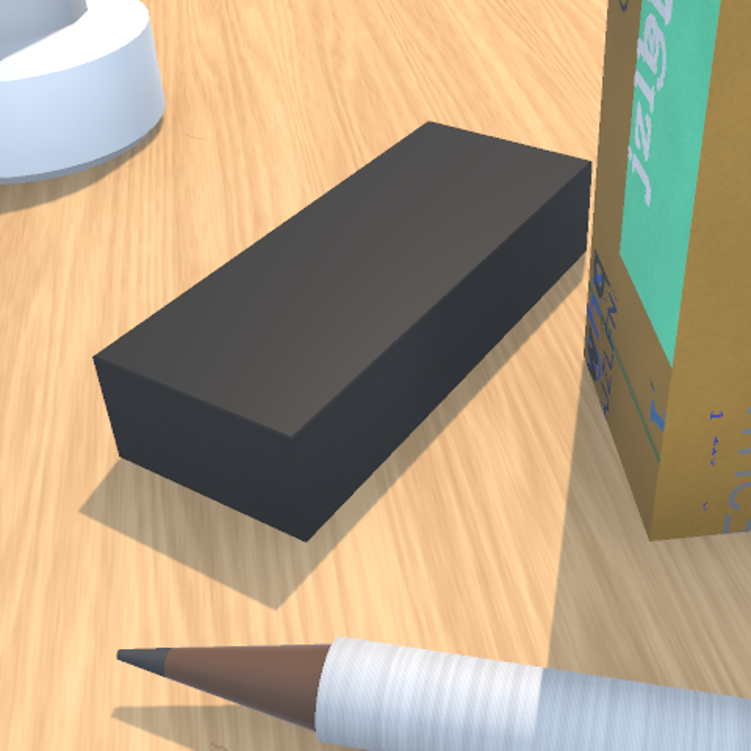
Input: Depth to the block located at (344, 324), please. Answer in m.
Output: 0.207 metres
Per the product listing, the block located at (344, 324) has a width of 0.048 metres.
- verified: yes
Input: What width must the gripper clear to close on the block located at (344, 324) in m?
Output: 0.048 metres
